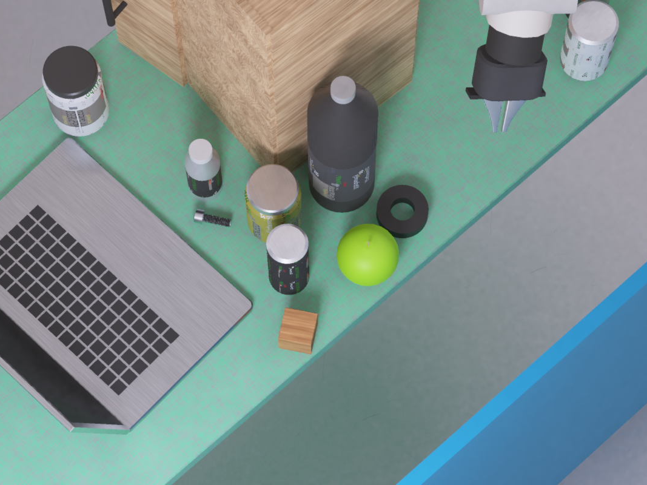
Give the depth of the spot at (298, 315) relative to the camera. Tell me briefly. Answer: 280 centimetres or so.
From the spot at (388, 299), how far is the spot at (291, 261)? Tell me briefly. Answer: Straight line: 105 centimetres.
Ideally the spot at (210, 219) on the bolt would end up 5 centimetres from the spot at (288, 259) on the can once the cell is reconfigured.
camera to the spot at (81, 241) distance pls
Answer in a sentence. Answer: It's roughly 287 centimetres from the lens.
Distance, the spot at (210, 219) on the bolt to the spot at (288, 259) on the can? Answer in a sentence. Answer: I get 19 centimetres.
